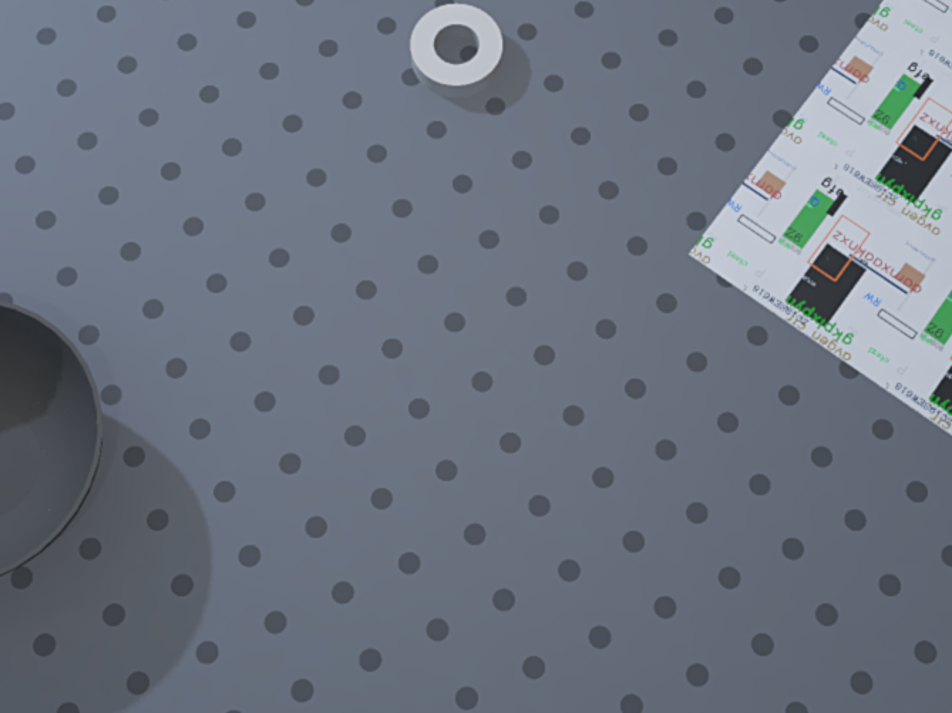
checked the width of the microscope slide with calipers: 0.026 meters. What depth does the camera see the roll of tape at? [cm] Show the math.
Real span ≈ 6.2 cm
Edge pixels: (411, 51), (501, 51)
Span in pixels = 501 - 411 = 90 px
Focal length ≈ 1610 px
Depth = focal length × real span / span in pixels = 1610 × 6.2 / 90 = 110.9 cm
